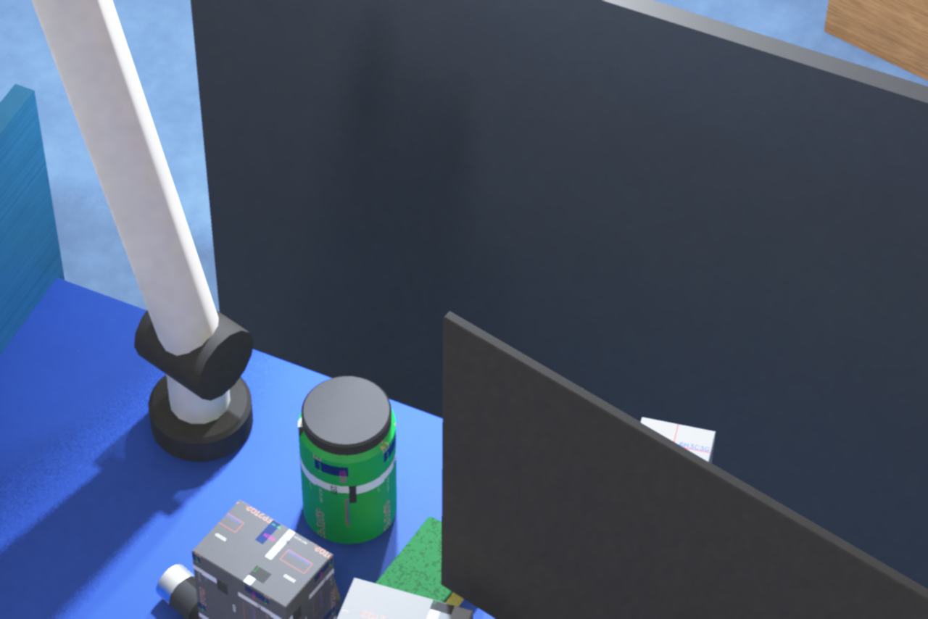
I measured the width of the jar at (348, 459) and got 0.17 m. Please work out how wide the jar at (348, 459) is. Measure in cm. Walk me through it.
Physical size = 17.0 cm, as given
There's nothing to calculate: the width is 17.0 cm.
